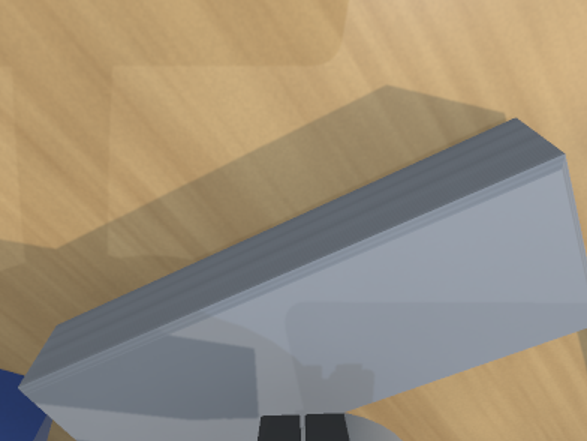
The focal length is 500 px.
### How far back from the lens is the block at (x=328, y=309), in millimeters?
83 mm

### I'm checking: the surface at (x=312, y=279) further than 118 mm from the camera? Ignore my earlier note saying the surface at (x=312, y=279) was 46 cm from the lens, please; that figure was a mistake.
no

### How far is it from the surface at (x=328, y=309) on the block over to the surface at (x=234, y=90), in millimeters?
40 mm

